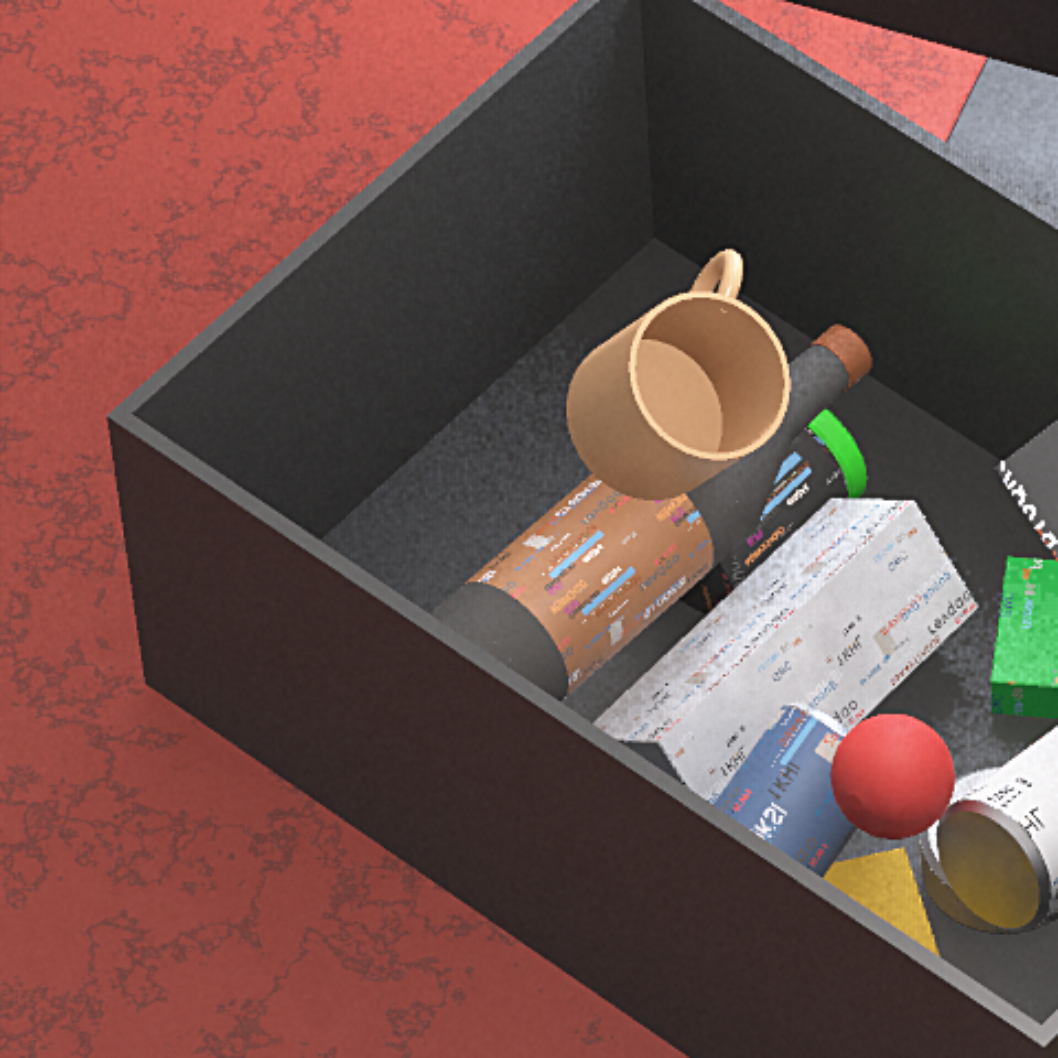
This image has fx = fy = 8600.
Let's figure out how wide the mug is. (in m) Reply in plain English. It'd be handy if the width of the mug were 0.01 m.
The true width of the mug is 0.11 m.
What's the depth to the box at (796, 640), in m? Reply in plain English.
The box at (796, 640) is at a depth of 4.34 m.
